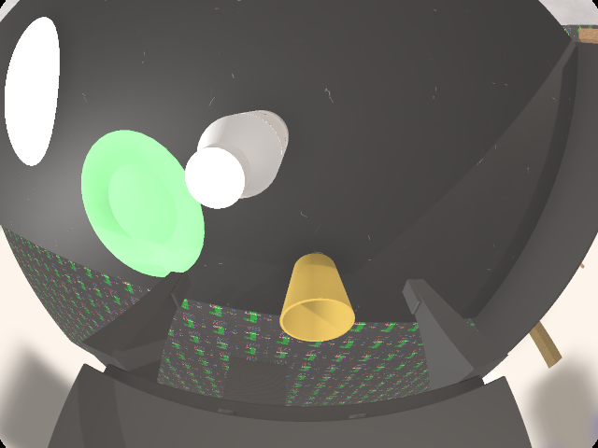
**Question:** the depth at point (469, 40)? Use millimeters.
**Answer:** 143 millimeters

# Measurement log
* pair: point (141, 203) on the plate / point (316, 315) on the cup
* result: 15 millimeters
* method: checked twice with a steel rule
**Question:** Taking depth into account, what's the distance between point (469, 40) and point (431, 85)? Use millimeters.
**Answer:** 86 millimeters

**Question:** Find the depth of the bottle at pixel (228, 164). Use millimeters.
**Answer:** 95 millimeters

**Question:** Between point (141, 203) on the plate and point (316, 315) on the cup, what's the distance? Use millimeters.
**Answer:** It looks closer to 263 millimeters, so I'd double-check that 15 millimeters.

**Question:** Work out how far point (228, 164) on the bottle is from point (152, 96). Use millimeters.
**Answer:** 192 millimeters

